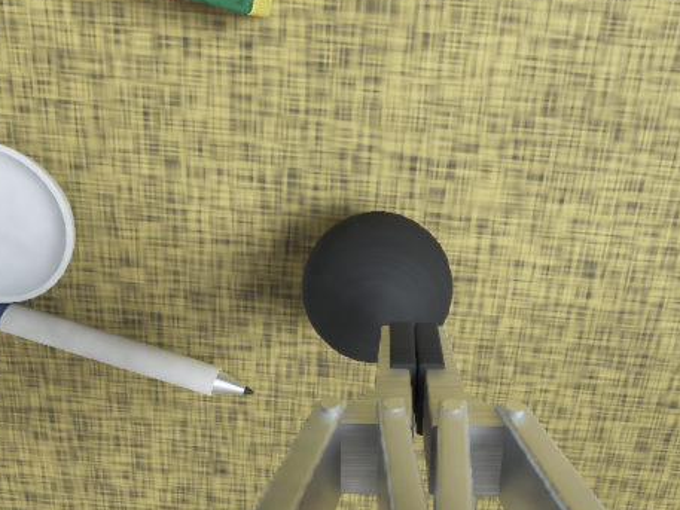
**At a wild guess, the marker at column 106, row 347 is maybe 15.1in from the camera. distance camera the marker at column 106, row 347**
About 11.7in.

